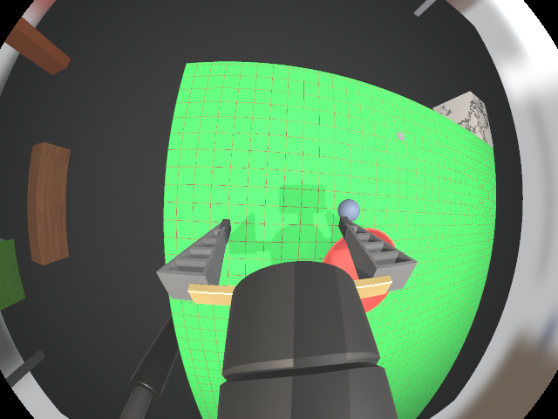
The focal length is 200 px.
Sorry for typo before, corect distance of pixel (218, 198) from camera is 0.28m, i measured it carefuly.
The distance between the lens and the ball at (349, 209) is 0.274m.
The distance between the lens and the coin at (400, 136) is 0.319m.
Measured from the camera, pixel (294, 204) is 0.296m away.
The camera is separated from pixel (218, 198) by 0.28m.
